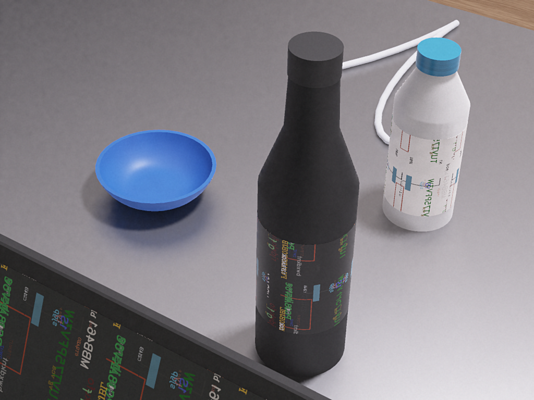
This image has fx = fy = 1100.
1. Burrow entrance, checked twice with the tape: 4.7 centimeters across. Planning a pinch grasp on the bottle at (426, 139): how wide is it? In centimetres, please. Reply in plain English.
About 5.2cm.
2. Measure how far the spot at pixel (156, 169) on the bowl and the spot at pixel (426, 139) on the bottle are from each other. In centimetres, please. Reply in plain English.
The distance is about 22.4cm.
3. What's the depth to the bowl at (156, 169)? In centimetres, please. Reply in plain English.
Its depth is about 87.4cm.
